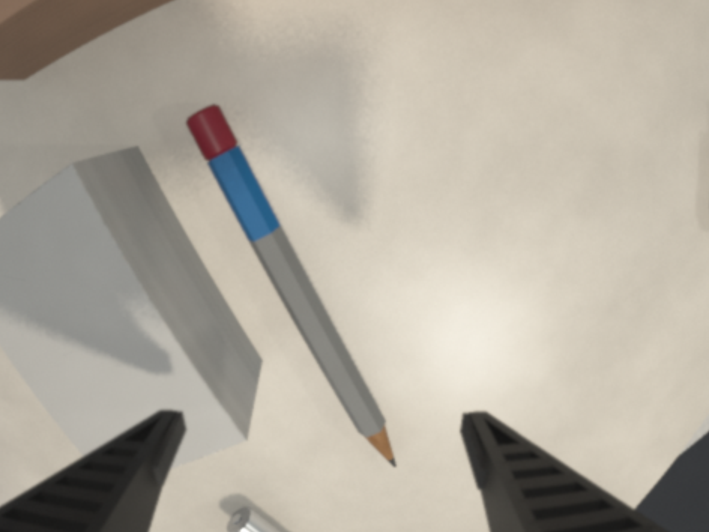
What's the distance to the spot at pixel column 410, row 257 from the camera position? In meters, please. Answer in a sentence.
The scene depth at the spot at pixel column 410, row 257 is 0.153 m.
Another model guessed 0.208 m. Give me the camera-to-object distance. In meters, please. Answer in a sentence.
The scene depth at the spot at pixel column 410, row 257 is 0.153 m.
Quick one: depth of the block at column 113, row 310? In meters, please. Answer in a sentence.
The distance between the lens and the block at column 113, row 310 is 0.105 m.
